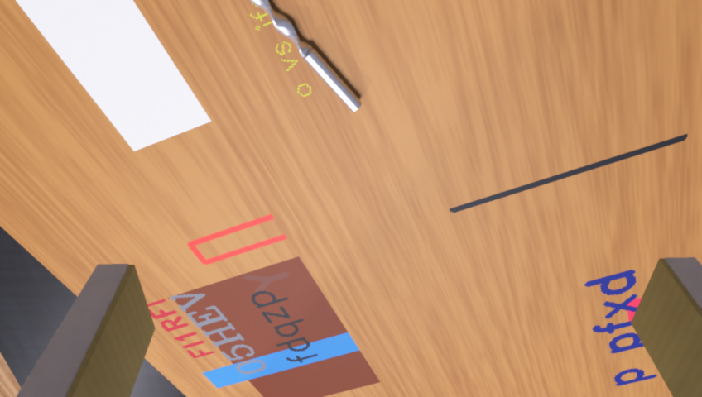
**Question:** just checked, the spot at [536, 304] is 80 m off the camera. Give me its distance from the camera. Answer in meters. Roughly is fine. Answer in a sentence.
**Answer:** It looks closer to 0.28 m, so I'd double-check that 80 m.

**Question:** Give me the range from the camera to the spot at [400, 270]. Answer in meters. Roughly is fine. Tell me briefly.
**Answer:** Around 0.26 m.

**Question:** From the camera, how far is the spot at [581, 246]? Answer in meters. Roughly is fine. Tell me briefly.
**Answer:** Around 0.25 m.

